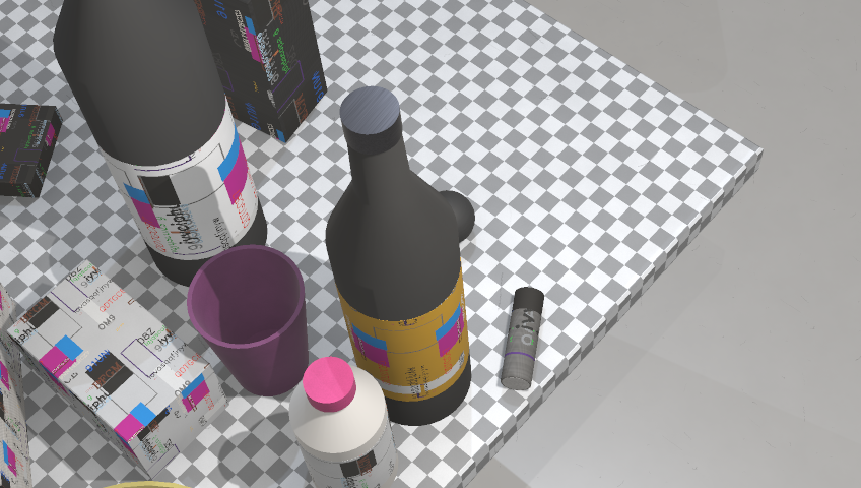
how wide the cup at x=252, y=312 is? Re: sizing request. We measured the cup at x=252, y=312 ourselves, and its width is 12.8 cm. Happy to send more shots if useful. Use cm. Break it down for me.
Actual size ≈ 12.8 cm, as given
Answer: 12.8 cm
